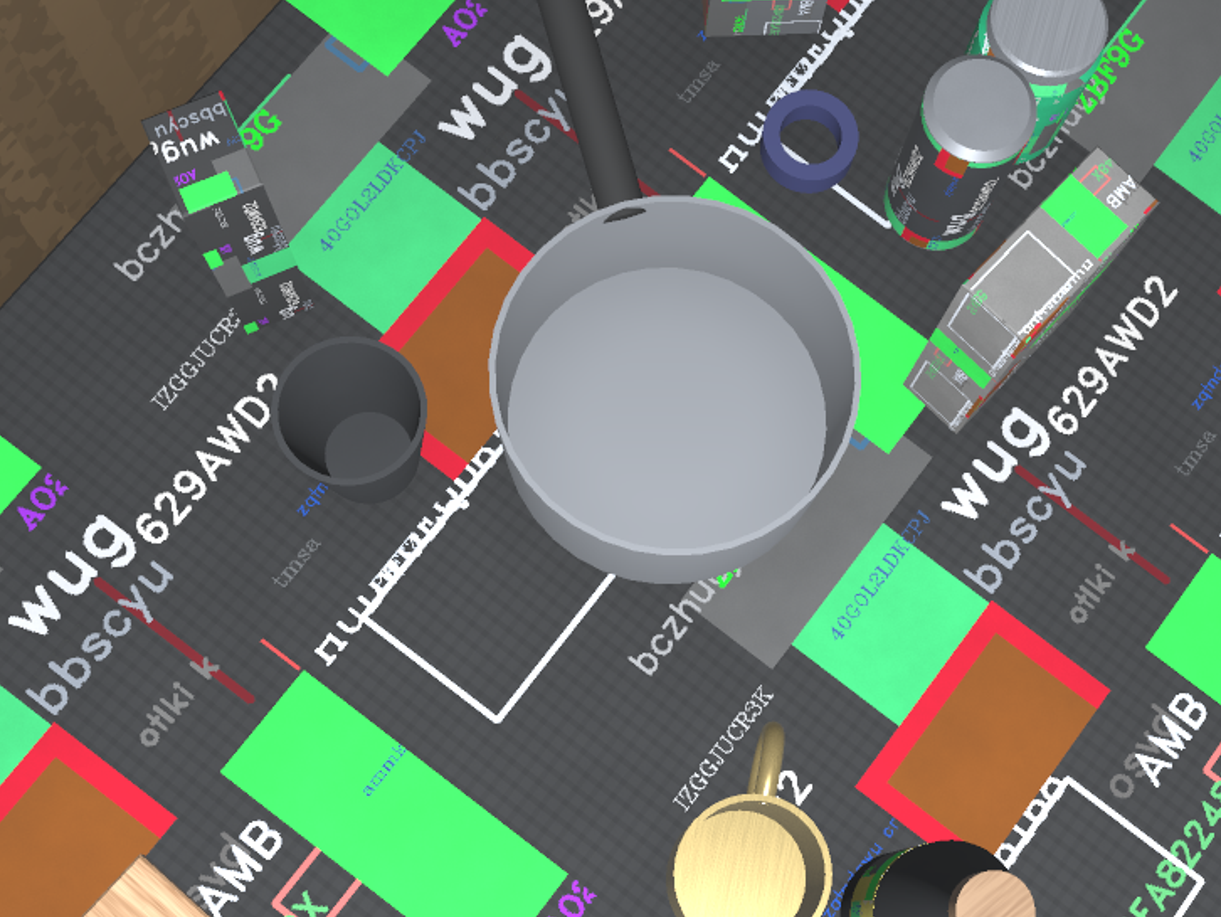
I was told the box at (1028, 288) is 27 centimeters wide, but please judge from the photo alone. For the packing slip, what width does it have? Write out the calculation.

Distance: about 89.0 cm
Endpoints: (990, 254), (1061, 322)
Size in the image = sqrt((1061 - 990)^2 + (322 - 254)^2) = 98 px
Focal length: about 2070 px
Real size = distance * size in the image / focal length = 89.0 * 98 / 2070 = 4.2 cm
